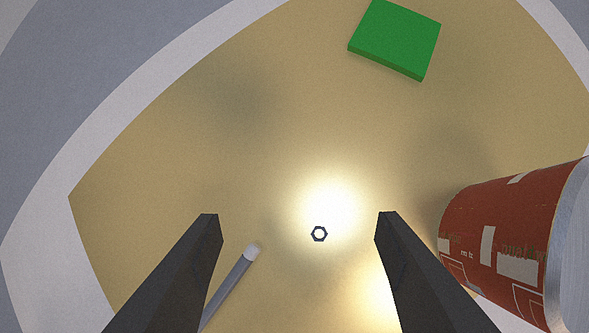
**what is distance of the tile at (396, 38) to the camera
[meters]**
approximately 0.17m

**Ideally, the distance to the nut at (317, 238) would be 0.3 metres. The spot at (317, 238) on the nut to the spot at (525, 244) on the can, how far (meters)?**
approximately 0.12m

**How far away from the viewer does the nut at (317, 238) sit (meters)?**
approximately 0.16m

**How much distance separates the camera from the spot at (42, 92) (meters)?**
approximately 1.232m

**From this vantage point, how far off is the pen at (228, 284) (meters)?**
approximately 0.159m

